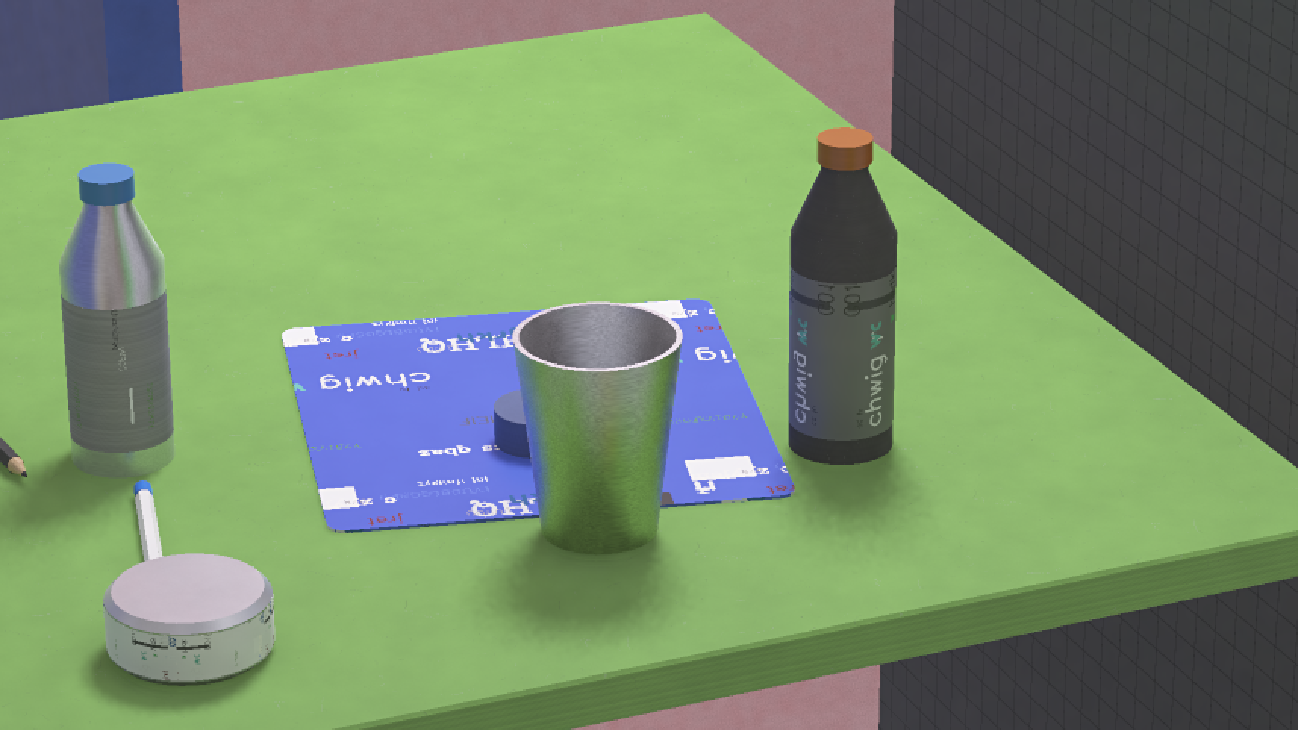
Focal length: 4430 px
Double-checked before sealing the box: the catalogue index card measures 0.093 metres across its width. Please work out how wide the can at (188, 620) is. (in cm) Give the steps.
Depth ≈ 221.1 cm
Opposite edges: (105, 623), (273, 616)
Size in the image = √((273 − 105)² + (623 − 616)²) = 168 px
Physical size = depth × size in the image ÷ focal length = 221.1 × 168 ÷ 4430 = 8.4 cm
